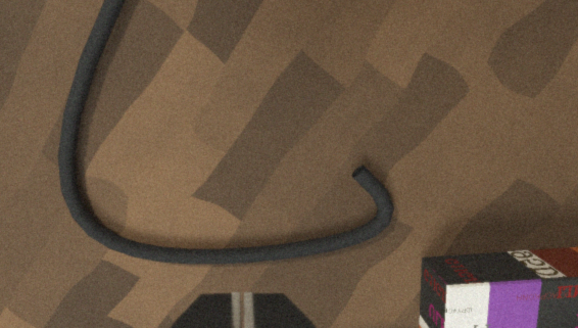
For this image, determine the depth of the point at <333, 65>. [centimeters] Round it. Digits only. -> 17
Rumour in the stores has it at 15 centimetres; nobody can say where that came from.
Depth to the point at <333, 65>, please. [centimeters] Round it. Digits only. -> 17
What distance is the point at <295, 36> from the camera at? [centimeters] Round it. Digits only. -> 17
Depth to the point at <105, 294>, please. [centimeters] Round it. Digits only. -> 19
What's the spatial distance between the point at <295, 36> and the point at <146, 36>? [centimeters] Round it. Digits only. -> 6
